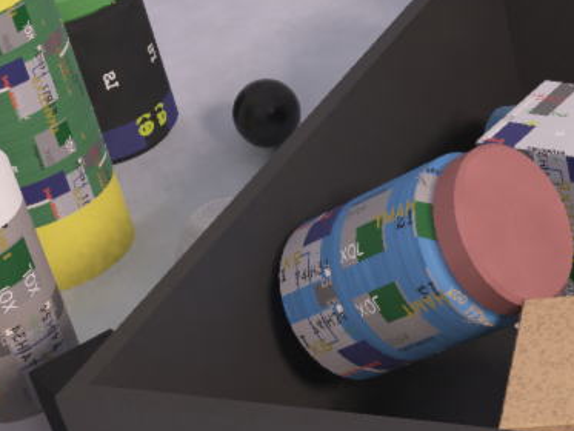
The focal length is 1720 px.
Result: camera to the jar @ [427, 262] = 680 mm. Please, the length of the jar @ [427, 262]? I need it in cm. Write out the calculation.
Distance = 68.0 cm (your figure)
Edges: (293, 328), (561, 200)
Size in the image = √((561 - 293)² + (328 - 200)²) = 297 px
Physical size = distance × size in the image / focal length = 68.0 × 297 / 1720 = 11.7 cm
